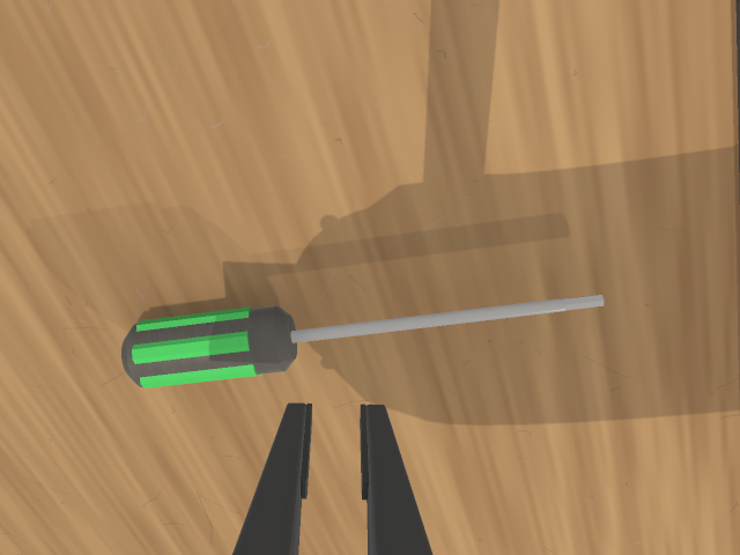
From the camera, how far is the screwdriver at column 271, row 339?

~174 millimeters

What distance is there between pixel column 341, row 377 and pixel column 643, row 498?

~115 millimeters

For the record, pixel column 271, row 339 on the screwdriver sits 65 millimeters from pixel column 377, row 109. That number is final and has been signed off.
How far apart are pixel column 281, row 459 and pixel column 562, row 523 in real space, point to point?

~156 millimeters

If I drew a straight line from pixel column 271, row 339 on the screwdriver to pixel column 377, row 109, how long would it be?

65 millimeters

